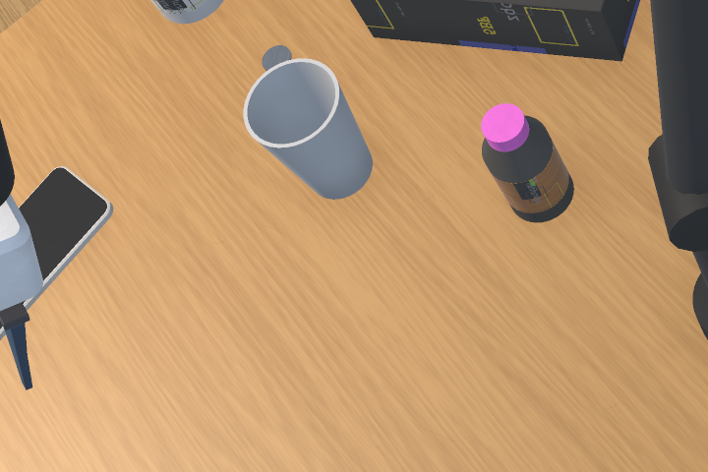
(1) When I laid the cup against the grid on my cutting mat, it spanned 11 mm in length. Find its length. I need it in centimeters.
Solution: About 11 cm, going by the photo. Is 11 mm a typo?
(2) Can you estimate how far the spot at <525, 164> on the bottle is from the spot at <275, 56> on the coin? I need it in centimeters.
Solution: 29.4 cm
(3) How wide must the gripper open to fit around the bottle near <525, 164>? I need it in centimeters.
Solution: 4.6 cm
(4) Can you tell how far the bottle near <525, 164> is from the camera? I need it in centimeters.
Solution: 117.3 cm
